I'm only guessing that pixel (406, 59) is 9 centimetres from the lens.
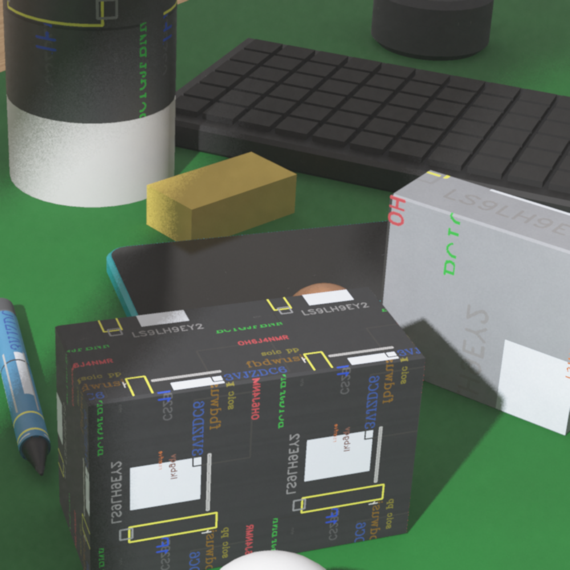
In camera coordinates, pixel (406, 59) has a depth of 86.4 centimetres.
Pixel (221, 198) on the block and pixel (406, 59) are 25.5 centimetres apart.
